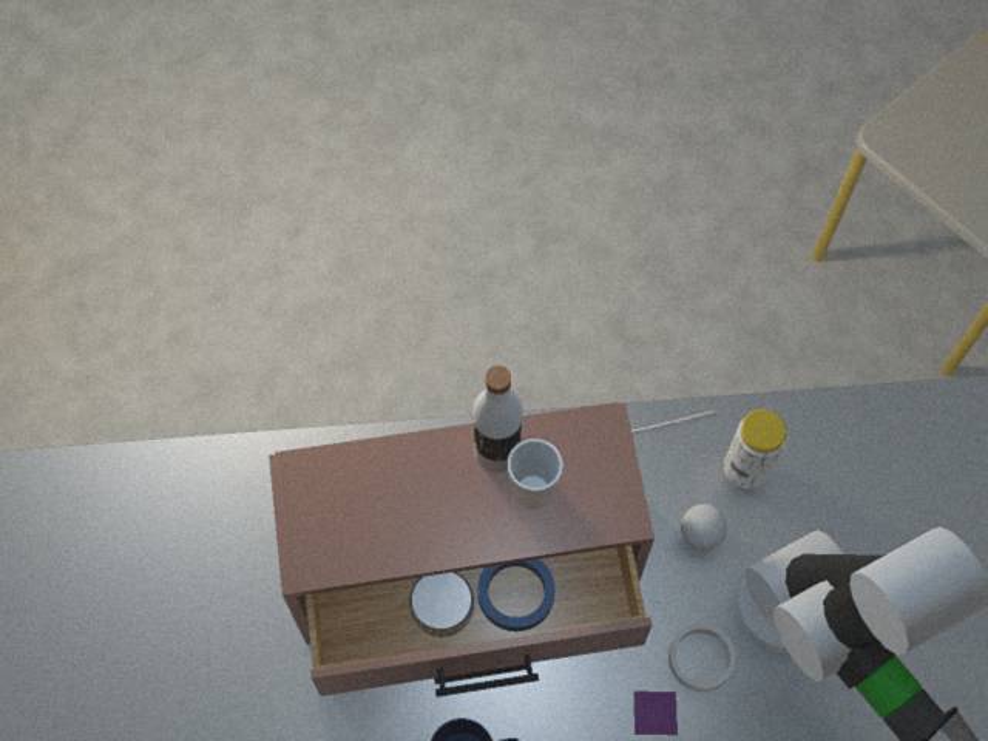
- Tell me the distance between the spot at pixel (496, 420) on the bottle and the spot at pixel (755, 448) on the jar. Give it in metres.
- Measured in 3D, the distance from the spot at pixel (496, 420) on the bottle to the spot at pixel (755, 448) on the jar is 0.45m.
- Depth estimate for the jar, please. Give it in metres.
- The jar is at a depth of 1.92m.
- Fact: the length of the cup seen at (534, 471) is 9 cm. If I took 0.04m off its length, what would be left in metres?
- That comes to 0.05m.
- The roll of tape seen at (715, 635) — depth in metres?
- The distance from the camera to the roll of tape seen at (715, 635) is 1.91m.
